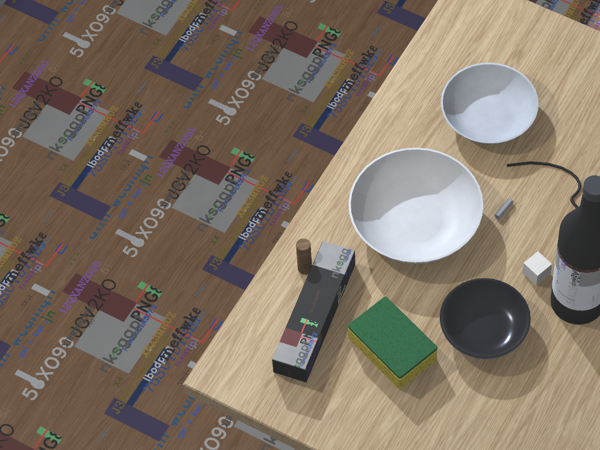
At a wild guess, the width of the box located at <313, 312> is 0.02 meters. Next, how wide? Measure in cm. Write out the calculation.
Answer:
Depth ~ 290.1 cm
Endpoints: (295, 303), (332, 319)
Size in the image = sqrt((332 - 295)**2 + (319 - 303)**2) = 40 px
Focal length ~ 2120 px
True size = depth * size in the image / focal length = 290.1 * 40 / 2120 = 5.5 cm
